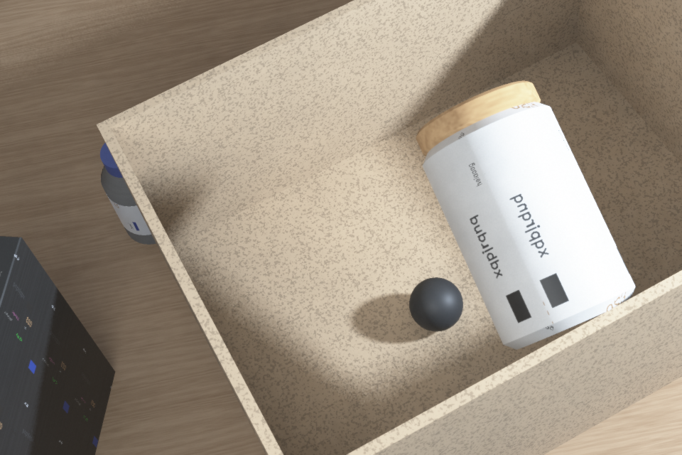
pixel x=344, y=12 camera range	32.1 in
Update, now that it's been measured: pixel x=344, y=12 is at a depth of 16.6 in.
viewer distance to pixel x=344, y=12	16.6 in
